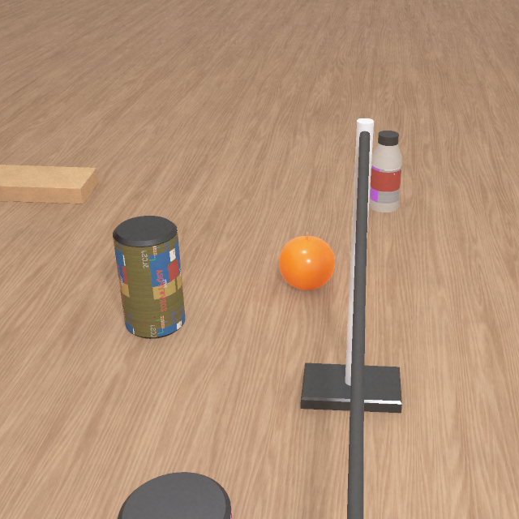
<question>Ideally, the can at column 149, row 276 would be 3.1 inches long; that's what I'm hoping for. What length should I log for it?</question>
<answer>Roughly 5.2 inches.</answer>
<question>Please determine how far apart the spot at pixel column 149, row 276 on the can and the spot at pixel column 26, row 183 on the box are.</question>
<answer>Roughly 17.3 inches.</answer>
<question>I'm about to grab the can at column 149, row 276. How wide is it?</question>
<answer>Roughly 2.5 inches.</answer>
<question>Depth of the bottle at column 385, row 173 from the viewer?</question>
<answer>Roughly 41.6 inches.</answer>
